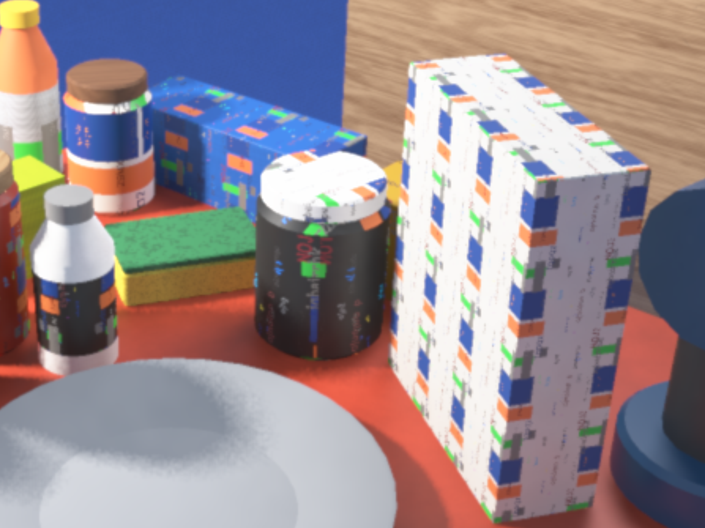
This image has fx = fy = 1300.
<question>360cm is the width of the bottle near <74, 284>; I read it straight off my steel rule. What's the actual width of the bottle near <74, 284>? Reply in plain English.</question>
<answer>360cm can't be right. It looks like about 5cm.</answer>
